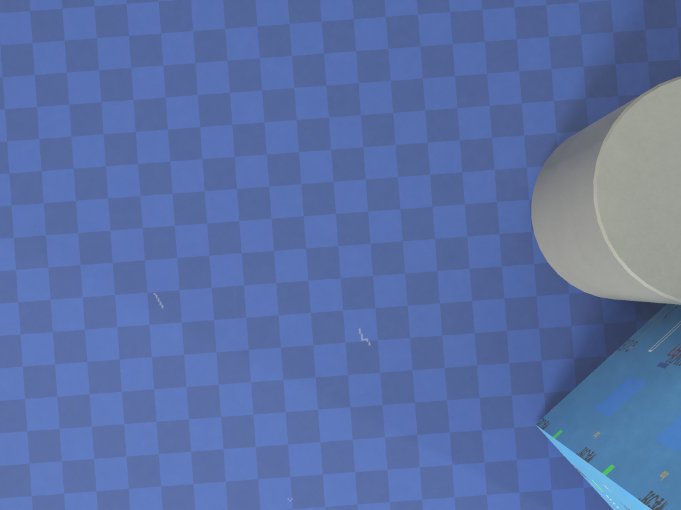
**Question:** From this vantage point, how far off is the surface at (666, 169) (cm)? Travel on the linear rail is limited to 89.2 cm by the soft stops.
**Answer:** 25.3

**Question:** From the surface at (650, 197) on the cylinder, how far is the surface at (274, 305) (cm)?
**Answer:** 11.7

